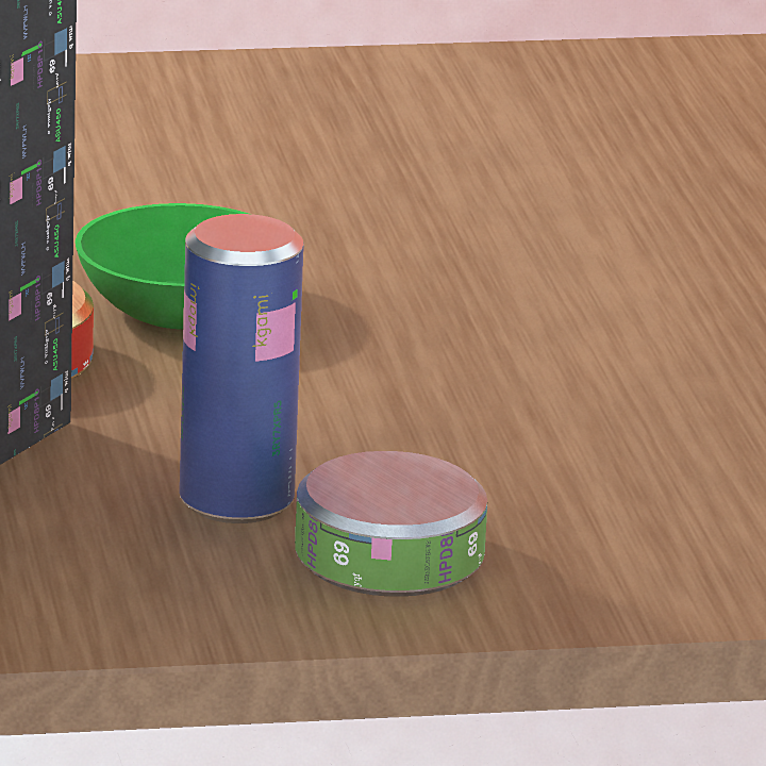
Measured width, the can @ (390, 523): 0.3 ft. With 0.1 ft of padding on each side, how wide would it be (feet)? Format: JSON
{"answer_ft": 0.5}
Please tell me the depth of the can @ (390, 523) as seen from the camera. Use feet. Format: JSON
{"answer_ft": 7.2}
